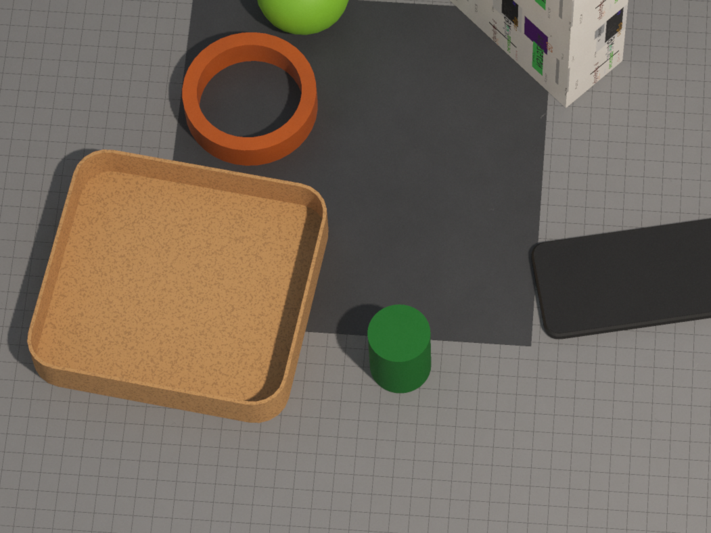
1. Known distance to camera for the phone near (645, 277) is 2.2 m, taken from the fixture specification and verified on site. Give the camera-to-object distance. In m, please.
2.2 m
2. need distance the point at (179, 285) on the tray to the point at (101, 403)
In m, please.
about 0.1 m
